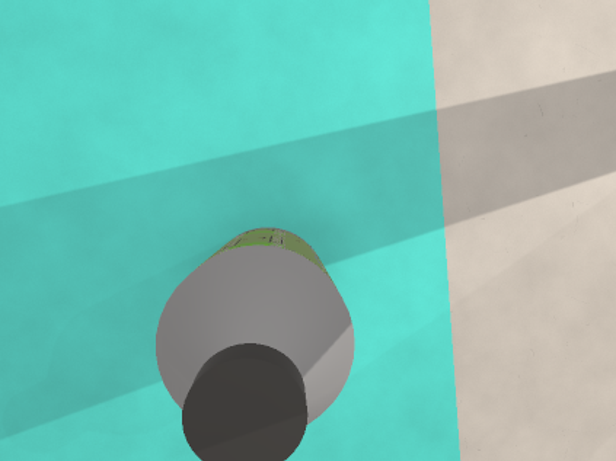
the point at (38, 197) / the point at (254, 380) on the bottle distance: 0.238 meters
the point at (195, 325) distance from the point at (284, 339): 0.029 meters
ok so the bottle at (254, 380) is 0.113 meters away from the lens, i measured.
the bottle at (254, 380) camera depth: 0.113 meters
